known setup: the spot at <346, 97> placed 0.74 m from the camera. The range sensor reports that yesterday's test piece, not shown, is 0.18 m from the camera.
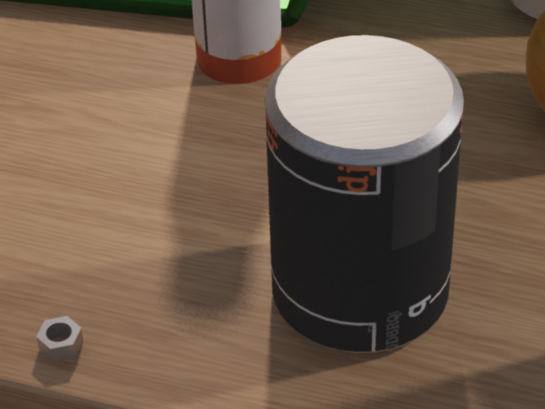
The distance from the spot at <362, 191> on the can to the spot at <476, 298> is 0.14 m.
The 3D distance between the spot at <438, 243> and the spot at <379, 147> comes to 0.081 m.
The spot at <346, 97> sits 0.74 m from the camera.
